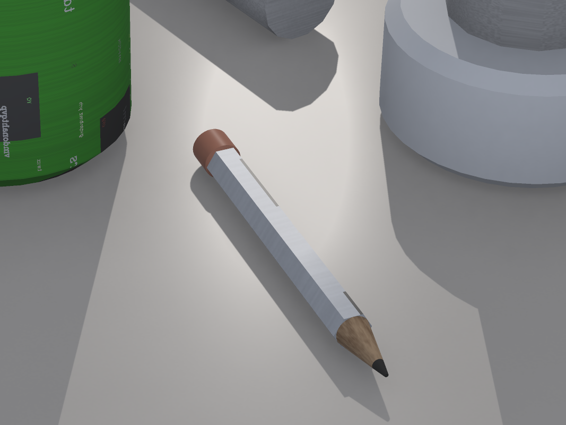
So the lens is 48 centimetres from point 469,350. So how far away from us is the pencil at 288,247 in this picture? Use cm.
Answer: 49.6 centimeters.
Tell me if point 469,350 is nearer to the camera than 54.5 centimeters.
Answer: Yep.
